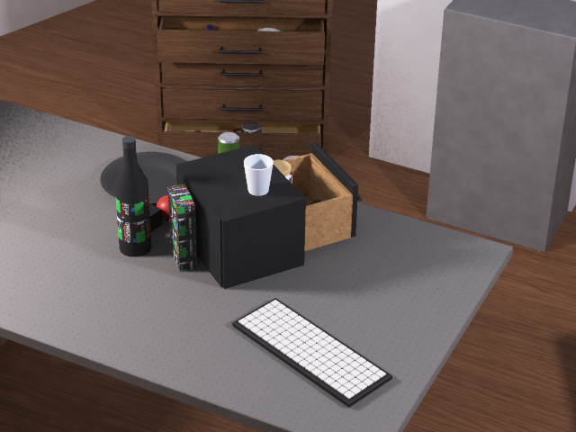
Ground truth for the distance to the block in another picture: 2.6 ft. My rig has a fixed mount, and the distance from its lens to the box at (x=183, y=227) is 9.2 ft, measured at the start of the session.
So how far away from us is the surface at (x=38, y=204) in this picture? Relative to the camera, the surface at (x=38, y=204) sits at a depth of 10 ft.
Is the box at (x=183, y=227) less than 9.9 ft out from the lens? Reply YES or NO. YES.
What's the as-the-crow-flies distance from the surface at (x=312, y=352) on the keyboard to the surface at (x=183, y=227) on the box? The Euclidean distance from the surface at (x=312, y=352) on the keyboard to the surface at (x=183, y=227) on the box measures 1.3 ft.
